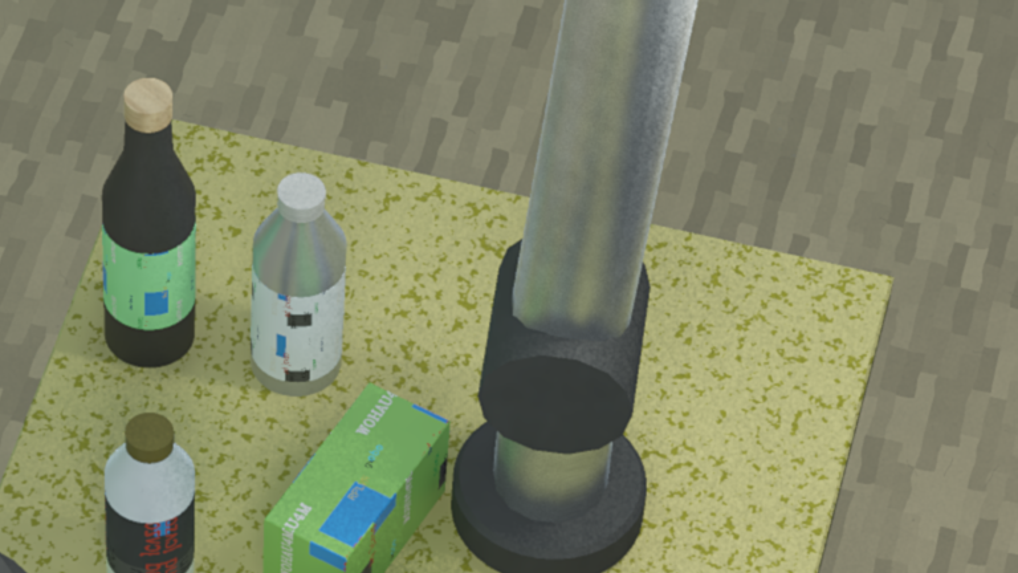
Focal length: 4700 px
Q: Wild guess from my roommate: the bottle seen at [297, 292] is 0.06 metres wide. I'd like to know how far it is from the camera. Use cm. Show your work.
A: True span: about 5.8 cm
Opposite edges: (252, 282), (344, 286)
Apparent span = sqrt((344 - 252)^2 + (286 - 282)^2) = 92 px
Depth = focal length * true span / apparent span = 4700 * 5.8 / 92 = 296.3 cm
